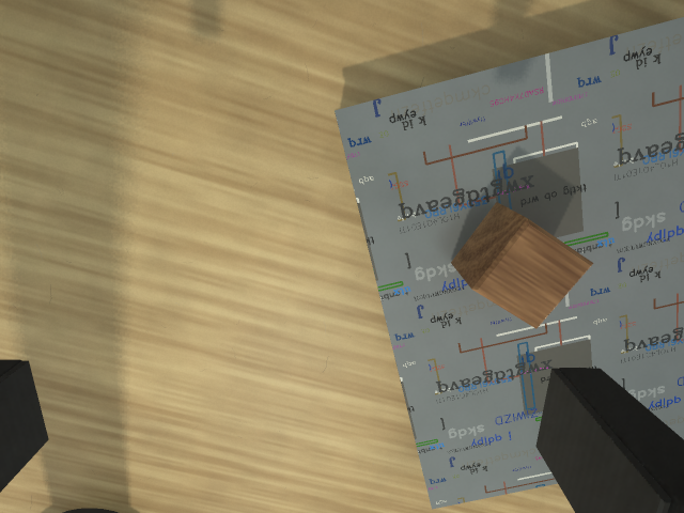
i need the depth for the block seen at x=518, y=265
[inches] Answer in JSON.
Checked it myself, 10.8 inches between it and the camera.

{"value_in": 10.8}

